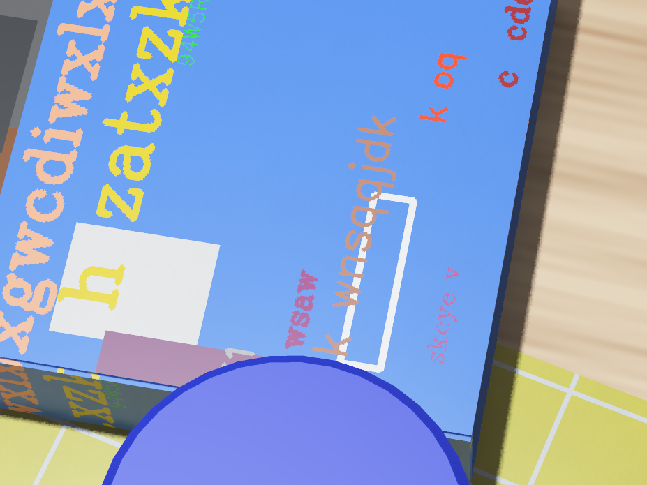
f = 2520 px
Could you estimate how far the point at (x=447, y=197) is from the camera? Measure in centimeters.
52.4 centimetres.
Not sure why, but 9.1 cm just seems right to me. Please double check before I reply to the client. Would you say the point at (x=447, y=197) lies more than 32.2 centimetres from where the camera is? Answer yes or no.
Yes.
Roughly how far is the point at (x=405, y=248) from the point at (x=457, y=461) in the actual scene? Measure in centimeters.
11 centimetres.
